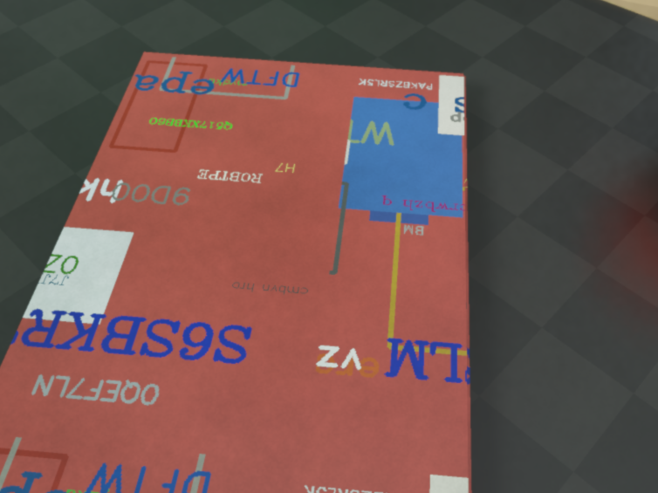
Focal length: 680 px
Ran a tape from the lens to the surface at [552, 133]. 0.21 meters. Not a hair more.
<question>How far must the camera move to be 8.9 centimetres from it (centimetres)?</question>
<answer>12.1 centimetres</answer>
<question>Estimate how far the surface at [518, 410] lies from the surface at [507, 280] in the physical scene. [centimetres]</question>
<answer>3.7 centimetres</answer>
